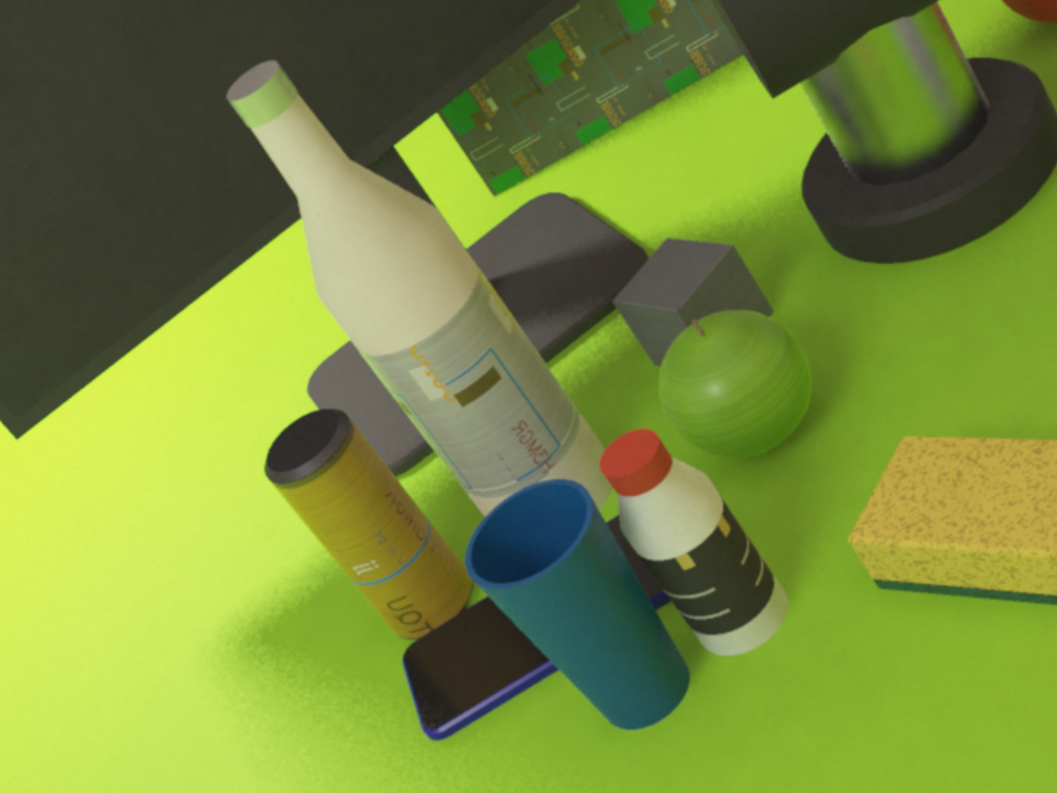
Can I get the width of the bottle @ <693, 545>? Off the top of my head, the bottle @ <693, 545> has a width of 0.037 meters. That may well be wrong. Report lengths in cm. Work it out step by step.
Distance from the camera ≈ 89.1 cm
Edges: (649, 568), (731, 512)
Size in the image = √((731 - 649)² + (568 - 512)²) = 99 px
Focal length ≈ 1960 px
Actual size = distance from the camera × size in the image / focal length = 89.1 × 99 / 1960 = 4.5 cm
